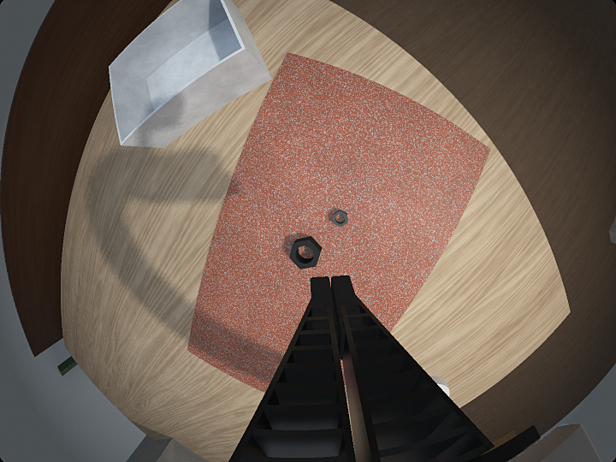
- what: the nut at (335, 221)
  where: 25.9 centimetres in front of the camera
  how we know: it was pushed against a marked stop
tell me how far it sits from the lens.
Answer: 25.9 centimetres
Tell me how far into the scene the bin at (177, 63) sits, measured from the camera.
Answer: approx. 25 centimetres
